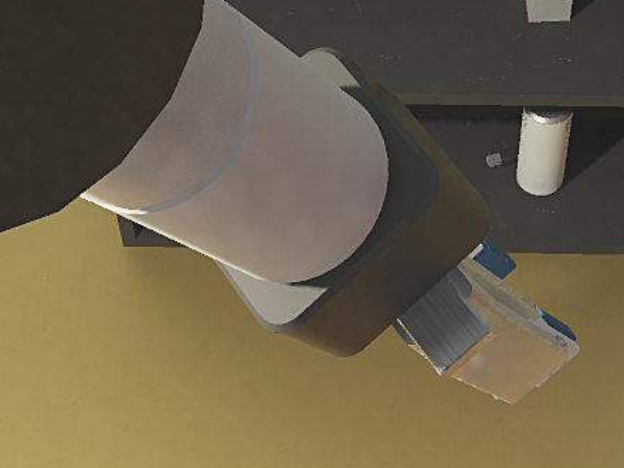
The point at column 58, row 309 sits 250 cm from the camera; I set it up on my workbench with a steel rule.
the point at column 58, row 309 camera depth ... 250 cm
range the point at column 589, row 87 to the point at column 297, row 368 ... 58.4 cm
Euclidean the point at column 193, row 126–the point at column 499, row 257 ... 31.5 cm
